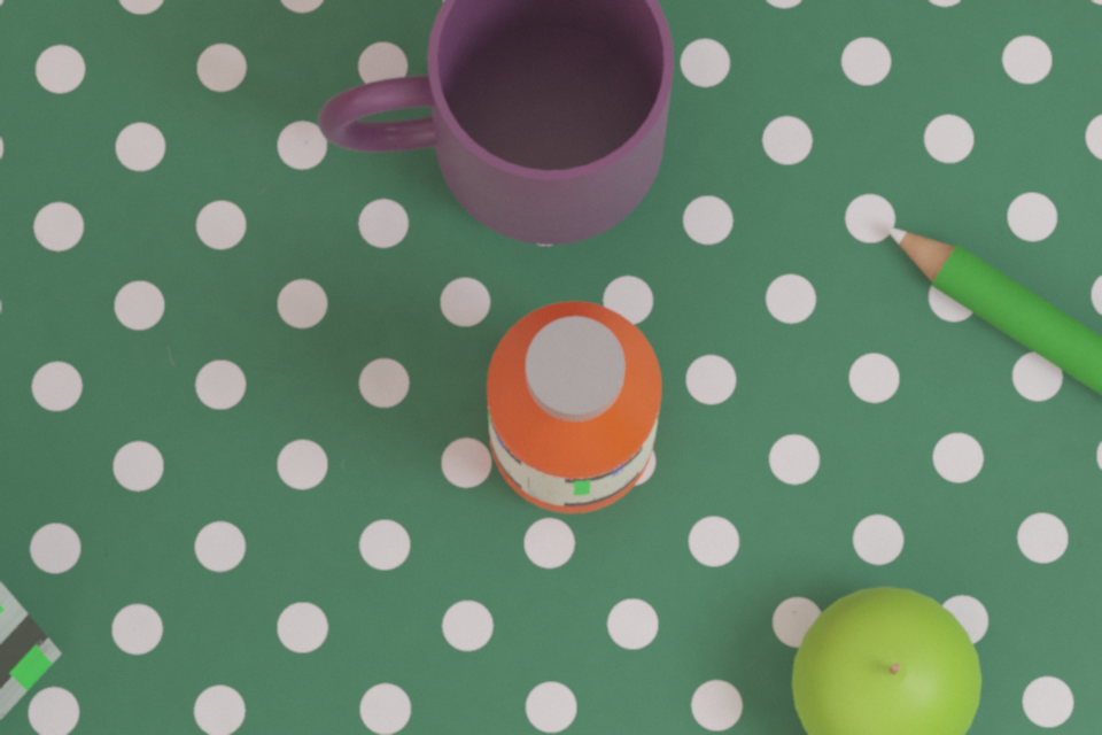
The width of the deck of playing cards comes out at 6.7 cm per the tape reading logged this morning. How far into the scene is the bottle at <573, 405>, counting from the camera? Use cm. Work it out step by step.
Physical size ≈ 5.3 cm
Edges: (488, 407), (659, 407)
Size in the image = 659 - 488 = 171 px
Focal length ≈ 4390 px
Distance = focal length × physical size / size in the image = 4390 × 5.3 / 171 = 136.1 cm
